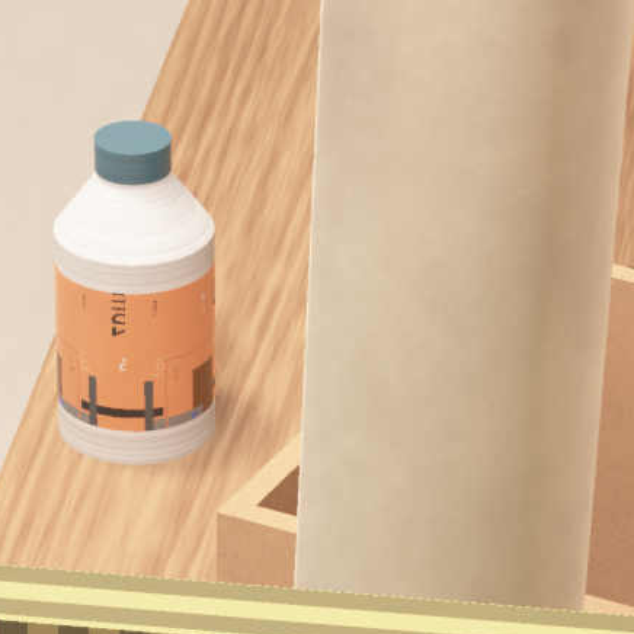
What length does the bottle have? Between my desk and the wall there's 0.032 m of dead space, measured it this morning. 0.14 m
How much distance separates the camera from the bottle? 1.82 m
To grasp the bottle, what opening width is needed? 0.06 m
